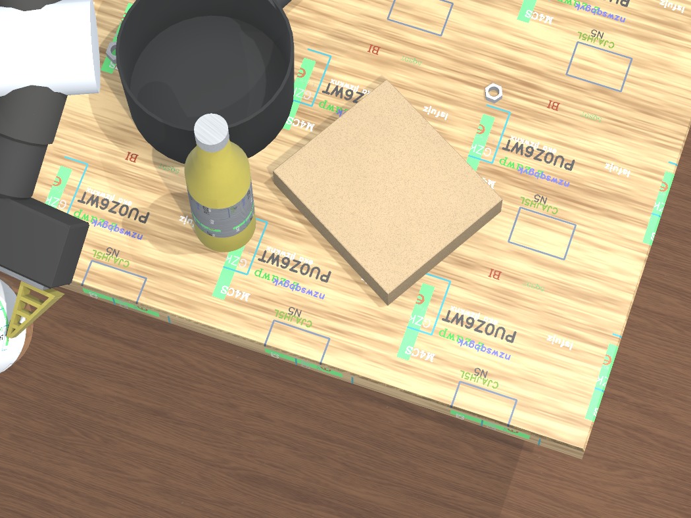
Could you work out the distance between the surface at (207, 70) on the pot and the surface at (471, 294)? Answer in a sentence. The straight-line distance between the surface at (207, 70) on the pot and the surface at (471, 294) is 0.3 m.
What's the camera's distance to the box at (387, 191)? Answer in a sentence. The depth of the box at (387, 191) is 2.3 m.
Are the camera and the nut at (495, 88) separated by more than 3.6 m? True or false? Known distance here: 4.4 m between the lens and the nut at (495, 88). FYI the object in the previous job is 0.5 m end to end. true
